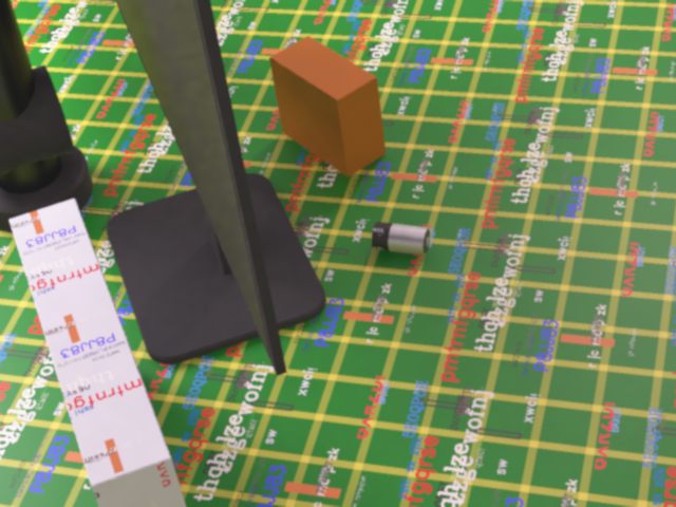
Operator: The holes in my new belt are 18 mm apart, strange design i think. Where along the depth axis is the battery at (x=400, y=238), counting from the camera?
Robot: 1323 mm
